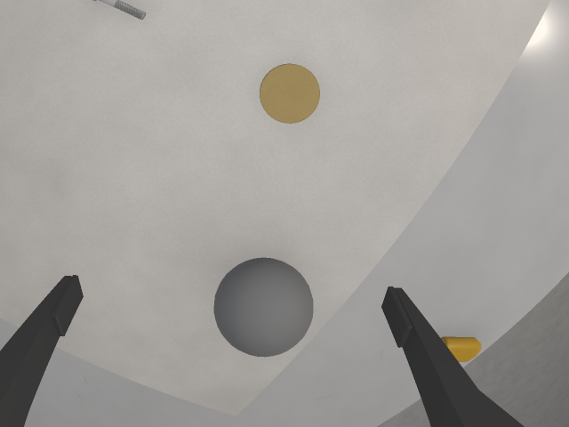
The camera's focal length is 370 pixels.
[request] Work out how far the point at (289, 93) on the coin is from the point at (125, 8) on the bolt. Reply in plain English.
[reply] It comes to 62mm.
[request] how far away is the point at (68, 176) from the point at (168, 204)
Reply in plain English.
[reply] It's about 42mm.
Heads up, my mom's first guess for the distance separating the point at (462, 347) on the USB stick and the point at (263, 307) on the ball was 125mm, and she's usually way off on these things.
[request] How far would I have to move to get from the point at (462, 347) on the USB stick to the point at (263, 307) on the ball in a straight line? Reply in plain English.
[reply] About 132mm.
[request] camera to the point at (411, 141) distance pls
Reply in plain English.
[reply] I'd say 137mm.
